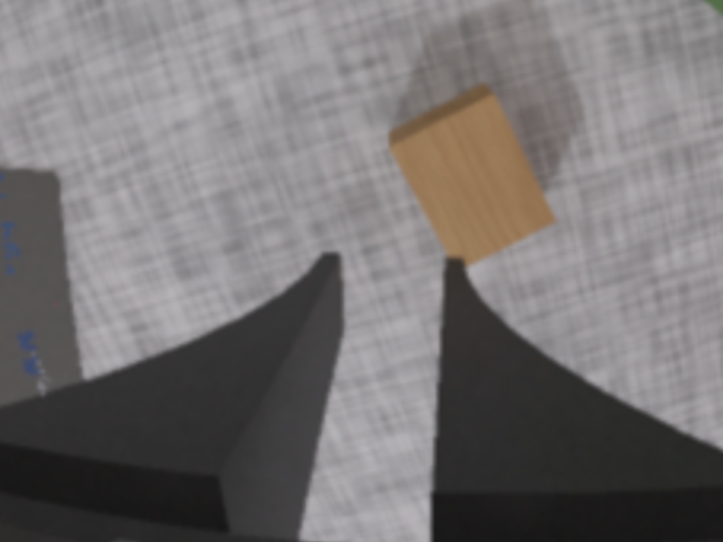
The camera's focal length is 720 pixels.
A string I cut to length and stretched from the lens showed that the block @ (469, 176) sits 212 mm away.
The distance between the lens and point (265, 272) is 252 mm.
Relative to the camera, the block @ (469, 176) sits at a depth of 212 mm.
